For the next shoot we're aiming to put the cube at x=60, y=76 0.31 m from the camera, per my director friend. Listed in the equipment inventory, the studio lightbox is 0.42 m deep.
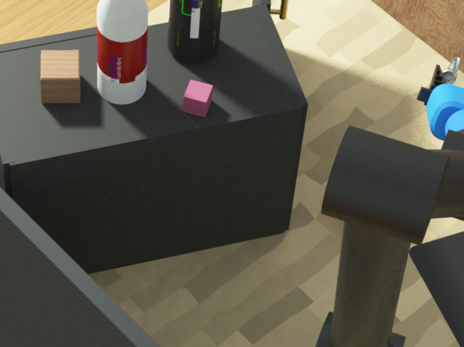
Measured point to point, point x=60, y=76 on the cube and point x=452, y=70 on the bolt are 0.47 m apart.
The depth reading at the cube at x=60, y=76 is 1.98 m.
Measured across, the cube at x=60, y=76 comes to 0.05 m.
